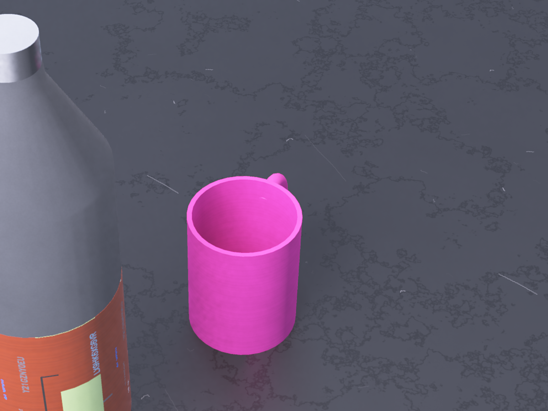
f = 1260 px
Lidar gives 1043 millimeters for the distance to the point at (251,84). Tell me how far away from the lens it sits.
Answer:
1043 millimeters
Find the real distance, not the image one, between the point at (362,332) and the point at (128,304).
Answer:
around 161 millimeters
